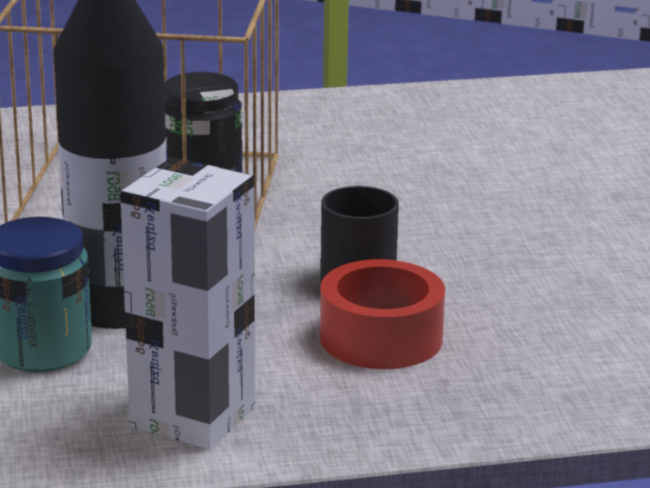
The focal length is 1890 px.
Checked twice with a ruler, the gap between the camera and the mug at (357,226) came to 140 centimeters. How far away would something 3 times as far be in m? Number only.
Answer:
4.2
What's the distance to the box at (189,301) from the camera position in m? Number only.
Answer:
1.19
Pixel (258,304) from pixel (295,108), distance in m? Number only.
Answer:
0.39
